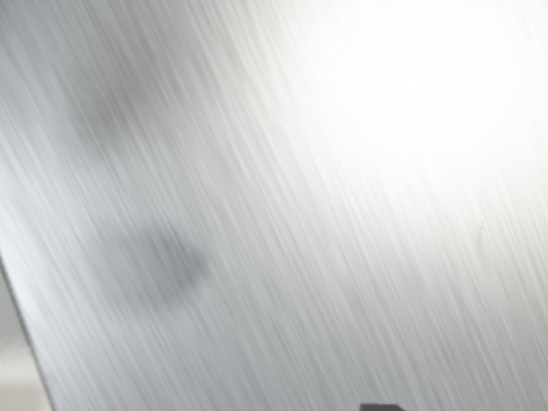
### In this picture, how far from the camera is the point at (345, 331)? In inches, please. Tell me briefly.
Close to 8.3 in.

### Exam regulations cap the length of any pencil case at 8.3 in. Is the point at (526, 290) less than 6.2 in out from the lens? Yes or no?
No

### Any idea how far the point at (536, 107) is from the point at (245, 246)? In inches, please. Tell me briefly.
approx 3.8 in

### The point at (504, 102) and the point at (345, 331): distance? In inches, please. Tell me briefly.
Estimated: 3.4 in.

